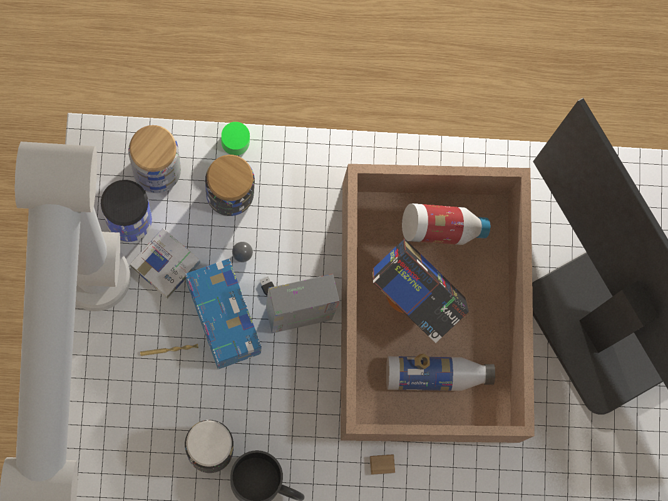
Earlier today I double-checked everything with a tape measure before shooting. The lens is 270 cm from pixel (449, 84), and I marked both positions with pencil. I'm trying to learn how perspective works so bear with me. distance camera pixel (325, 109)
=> ~268 cm
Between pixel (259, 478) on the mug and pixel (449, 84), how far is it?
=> ~103 cm
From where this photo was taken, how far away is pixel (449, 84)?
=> 270 cm
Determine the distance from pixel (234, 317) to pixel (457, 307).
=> ~25 cm
